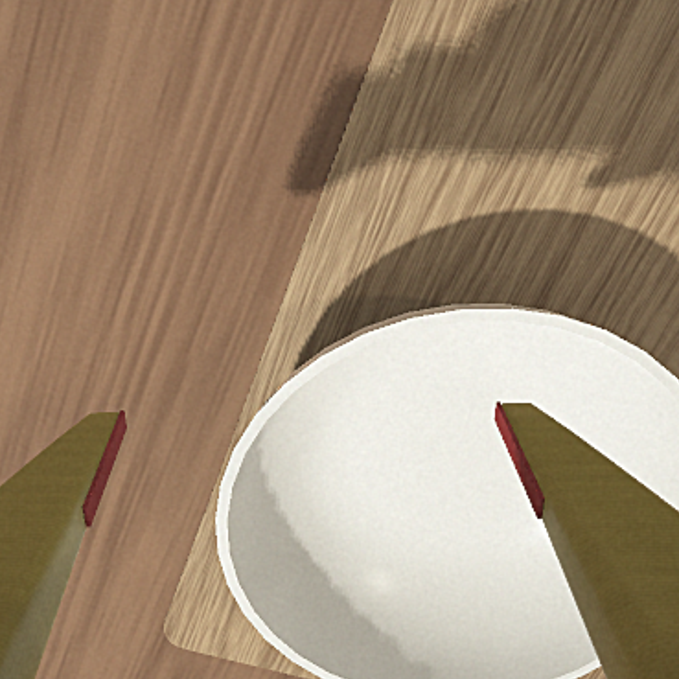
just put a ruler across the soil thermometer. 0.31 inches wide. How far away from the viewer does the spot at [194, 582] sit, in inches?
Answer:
roughly 9.5 inches
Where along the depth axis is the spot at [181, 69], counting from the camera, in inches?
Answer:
roughly 6.5 inches
